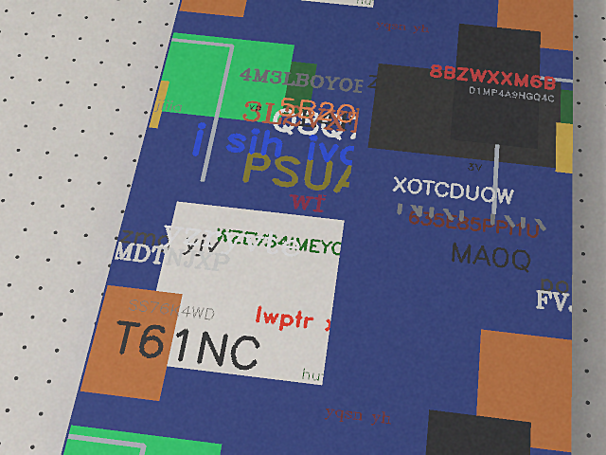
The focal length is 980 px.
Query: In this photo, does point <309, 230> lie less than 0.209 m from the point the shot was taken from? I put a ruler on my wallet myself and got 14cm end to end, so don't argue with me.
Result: No
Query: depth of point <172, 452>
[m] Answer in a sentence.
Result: It's 0.263 m away.
